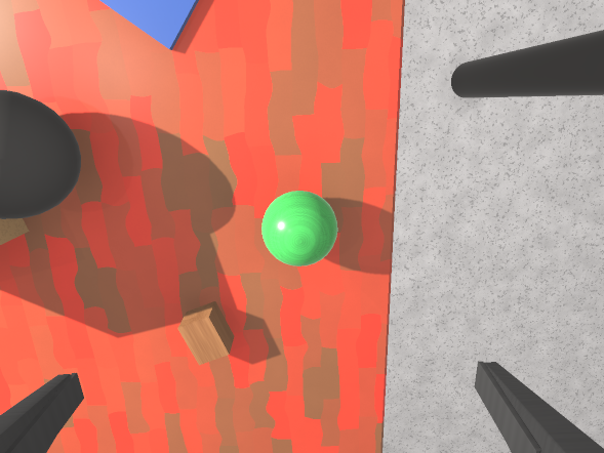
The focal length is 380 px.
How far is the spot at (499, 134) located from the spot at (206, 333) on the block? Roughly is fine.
107cm
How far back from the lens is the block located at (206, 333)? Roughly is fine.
25cm
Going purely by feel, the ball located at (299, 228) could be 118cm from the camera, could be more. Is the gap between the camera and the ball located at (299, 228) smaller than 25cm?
yes
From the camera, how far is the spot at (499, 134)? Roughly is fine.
106cm
